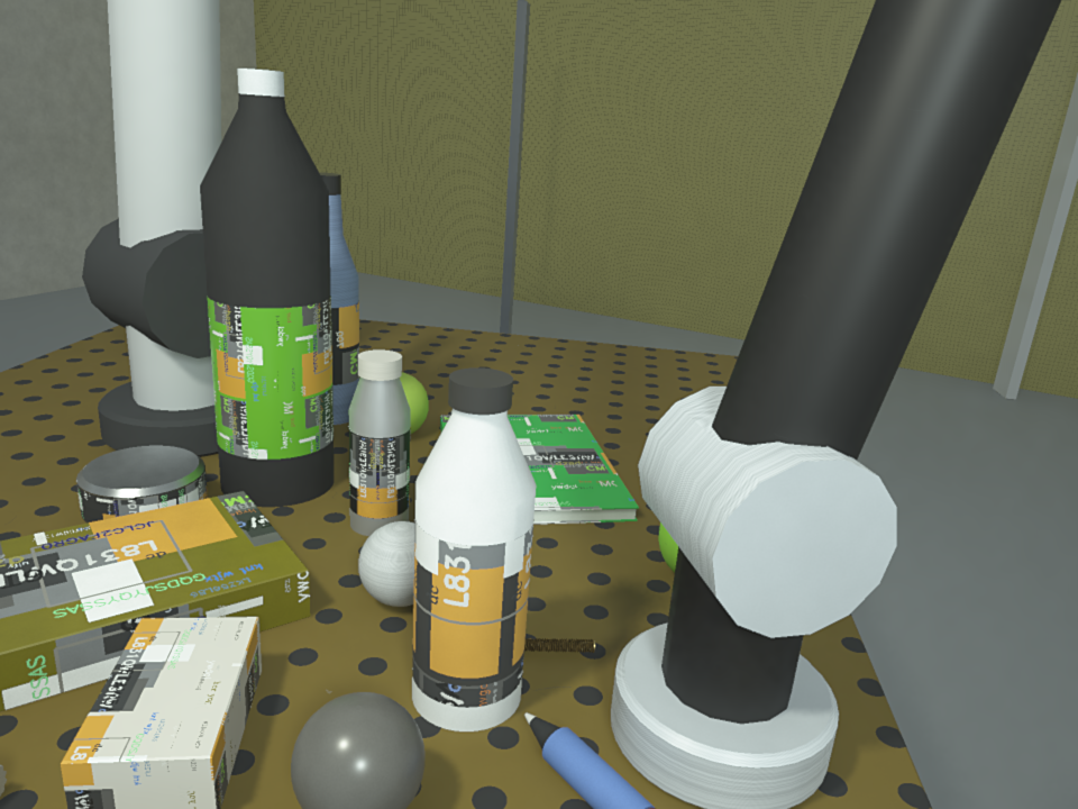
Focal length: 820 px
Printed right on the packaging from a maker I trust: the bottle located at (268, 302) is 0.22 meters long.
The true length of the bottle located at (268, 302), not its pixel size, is 0.22 meters.
